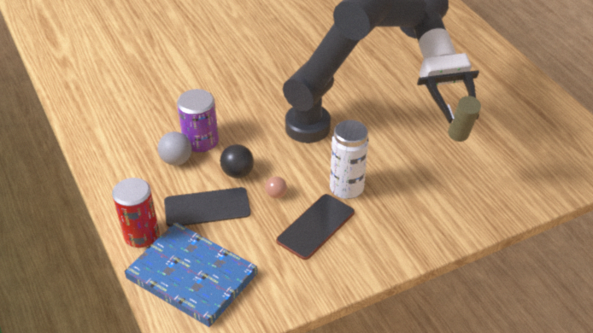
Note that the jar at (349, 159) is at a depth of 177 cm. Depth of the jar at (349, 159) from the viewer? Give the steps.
Depth ≈ 177.0 cm, as given
No estimate is needed, so the answer is 177.0 cm.
